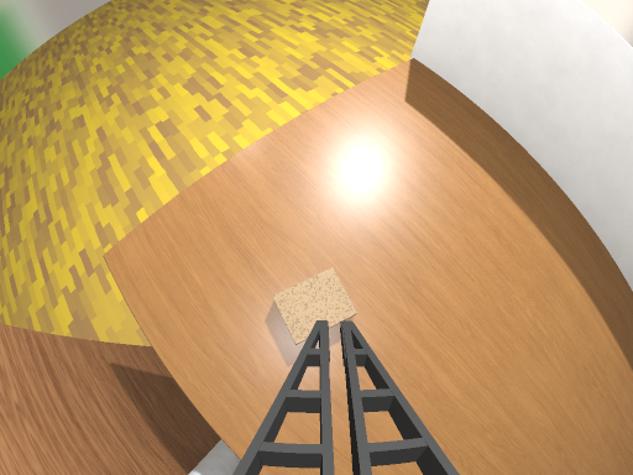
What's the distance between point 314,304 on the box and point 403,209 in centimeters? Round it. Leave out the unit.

24

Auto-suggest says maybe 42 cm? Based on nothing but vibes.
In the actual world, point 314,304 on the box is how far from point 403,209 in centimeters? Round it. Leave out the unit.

24

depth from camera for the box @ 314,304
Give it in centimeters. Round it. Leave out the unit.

41

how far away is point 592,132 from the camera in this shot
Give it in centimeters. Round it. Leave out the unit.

42

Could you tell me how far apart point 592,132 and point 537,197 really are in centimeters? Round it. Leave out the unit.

21

